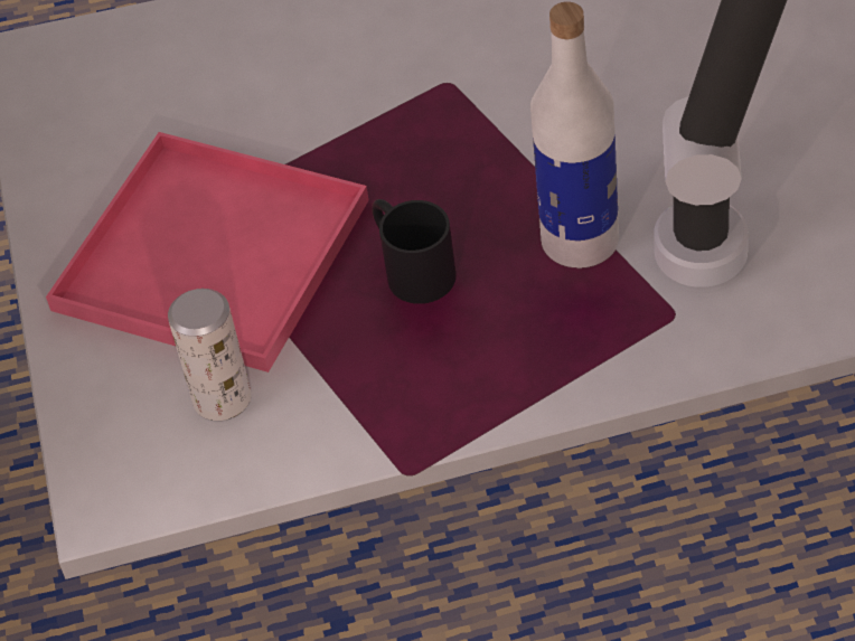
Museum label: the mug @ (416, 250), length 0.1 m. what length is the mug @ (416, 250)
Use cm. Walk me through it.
Real span = 10.0 cm (from the question)
Answer: 10.0 cm
